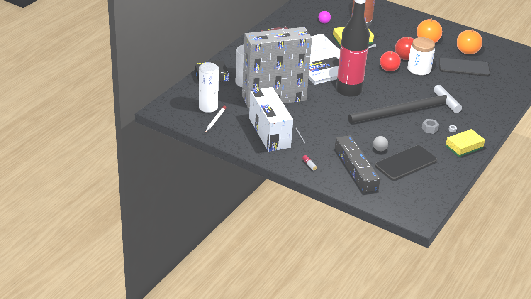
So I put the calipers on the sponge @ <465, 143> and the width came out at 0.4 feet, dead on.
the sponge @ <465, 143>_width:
0.4 feet
